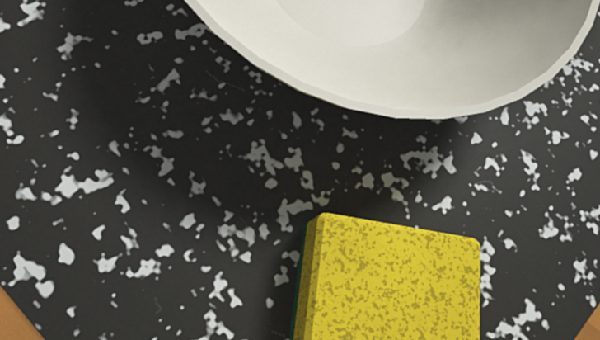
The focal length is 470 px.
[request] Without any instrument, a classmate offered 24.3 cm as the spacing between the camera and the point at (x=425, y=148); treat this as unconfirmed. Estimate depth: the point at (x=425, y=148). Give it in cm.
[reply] 20.7
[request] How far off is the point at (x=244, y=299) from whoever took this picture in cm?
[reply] 17.4
